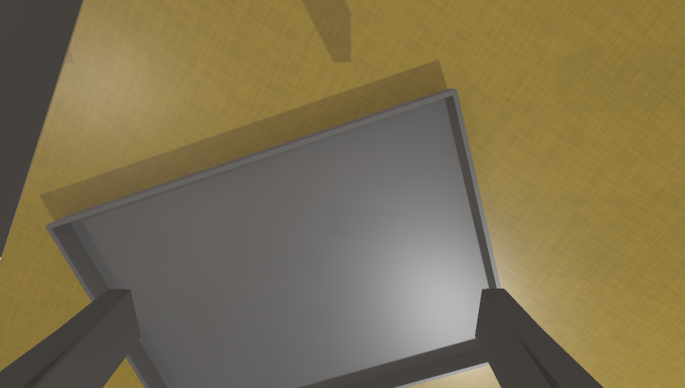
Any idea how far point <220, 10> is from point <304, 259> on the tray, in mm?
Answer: 139 mm.
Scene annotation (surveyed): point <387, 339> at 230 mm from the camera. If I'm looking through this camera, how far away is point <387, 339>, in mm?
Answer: 230 mm.
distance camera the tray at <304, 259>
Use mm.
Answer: 213 mm.
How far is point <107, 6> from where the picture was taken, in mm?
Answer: 174 mm.
